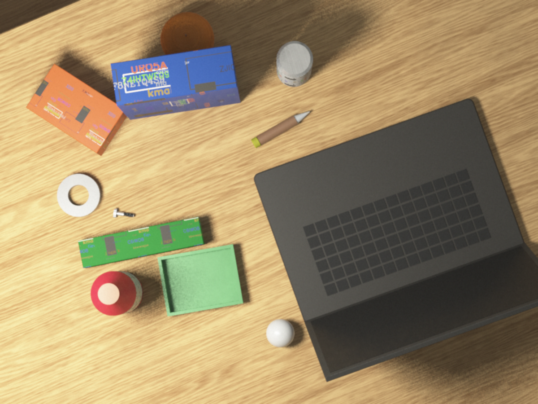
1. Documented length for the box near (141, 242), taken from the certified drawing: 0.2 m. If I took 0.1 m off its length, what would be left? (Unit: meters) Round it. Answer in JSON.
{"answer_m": 0.1}
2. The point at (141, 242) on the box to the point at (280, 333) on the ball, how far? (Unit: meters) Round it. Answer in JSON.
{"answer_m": 0.3}
